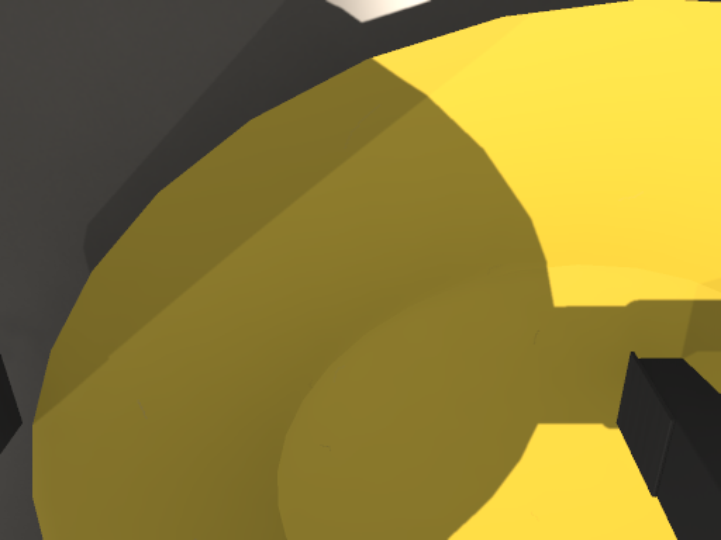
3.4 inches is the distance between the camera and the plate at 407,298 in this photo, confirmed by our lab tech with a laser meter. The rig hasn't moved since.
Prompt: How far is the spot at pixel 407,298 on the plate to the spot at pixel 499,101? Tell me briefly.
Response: I get 1.2 inches.

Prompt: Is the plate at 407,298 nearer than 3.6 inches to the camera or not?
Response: Yes.

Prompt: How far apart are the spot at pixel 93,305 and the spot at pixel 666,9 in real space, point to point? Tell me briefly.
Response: 2.6 inches

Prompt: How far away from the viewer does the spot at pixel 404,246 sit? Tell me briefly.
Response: The camera is 3.1 inches from the spot at pixel 404,246.

